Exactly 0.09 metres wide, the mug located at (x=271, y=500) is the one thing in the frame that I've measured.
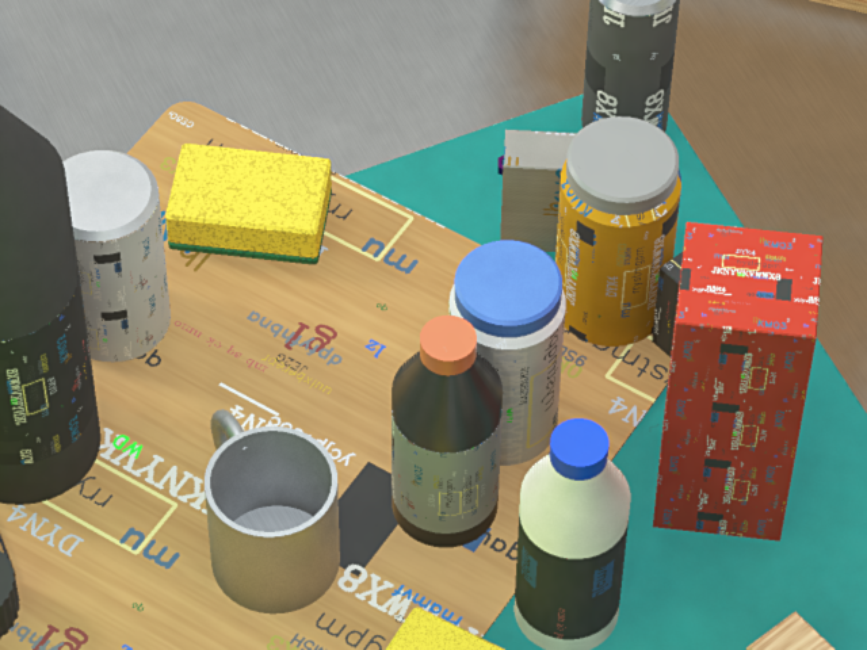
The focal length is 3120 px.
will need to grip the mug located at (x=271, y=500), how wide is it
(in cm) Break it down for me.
Physical size: about 9.0 cm (given)
There's nothing to calculate: the width is 9.0 cm.
